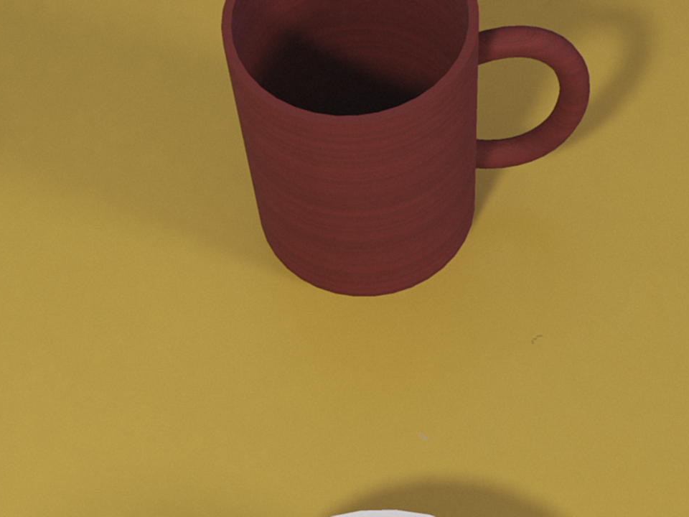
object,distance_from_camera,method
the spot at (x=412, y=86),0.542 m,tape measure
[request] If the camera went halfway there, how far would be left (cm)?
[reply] It works out to 27.1 cm.
